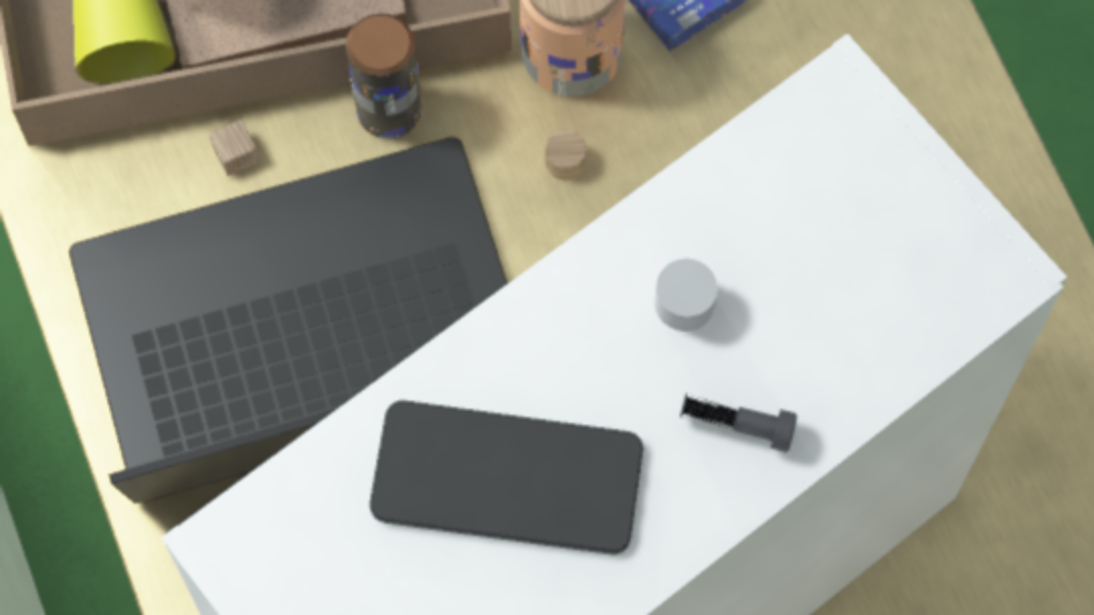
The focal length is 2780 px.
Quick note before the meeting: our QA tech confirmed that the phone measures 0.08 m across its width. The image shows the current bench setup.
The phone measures 0.08 m across.
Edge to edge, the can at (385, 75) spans 0.05 m.
